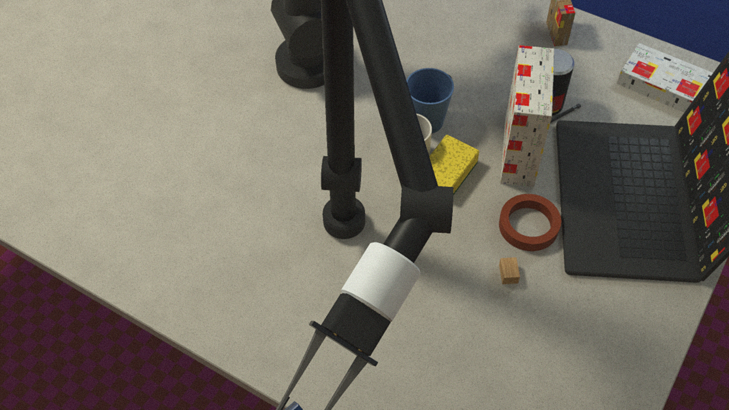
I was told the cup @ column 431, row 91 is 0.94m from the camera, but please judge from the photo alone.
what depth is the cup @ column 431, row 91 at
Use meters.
1.65
